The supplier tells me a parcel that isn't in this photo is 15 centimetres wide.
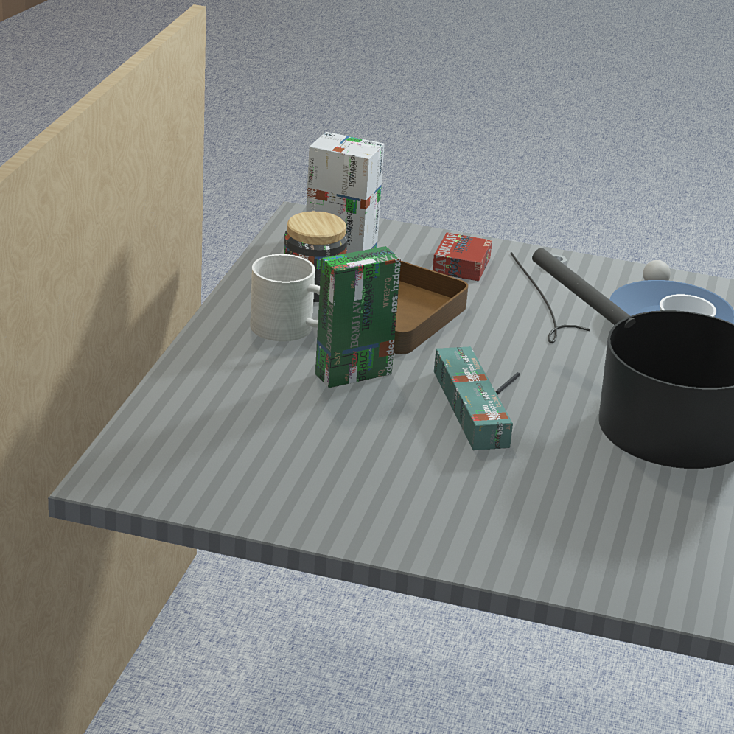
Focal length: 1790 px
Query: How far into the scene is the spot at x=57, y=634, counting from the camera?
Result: about 257 centimetres
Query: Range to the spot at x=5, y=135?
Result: about 477 centimetres
